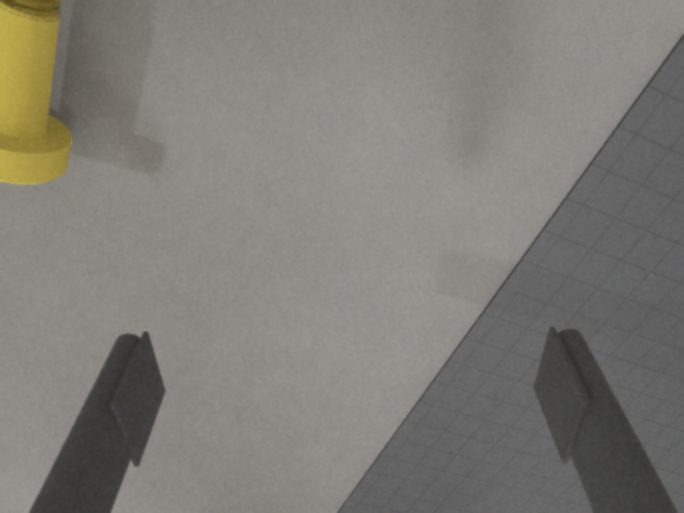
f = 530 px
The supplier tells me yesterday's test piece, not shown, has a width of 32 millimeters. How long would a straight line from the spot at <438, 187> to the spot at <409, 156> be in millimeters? 13
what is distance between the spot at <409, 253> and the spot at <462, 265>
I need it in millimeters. 17
